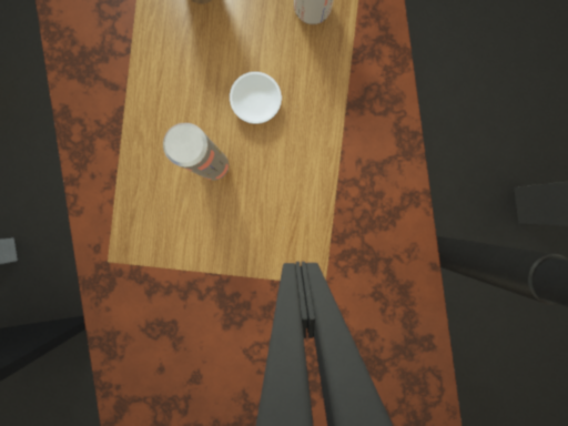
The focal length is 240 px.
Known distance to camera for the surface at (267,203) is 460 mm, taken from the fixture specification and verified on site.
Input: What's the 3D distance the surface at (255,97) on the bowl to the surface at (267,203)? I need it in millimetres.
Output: about 205 mm
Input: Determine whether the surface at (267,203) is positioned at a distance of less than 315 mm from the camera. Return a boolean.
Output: false
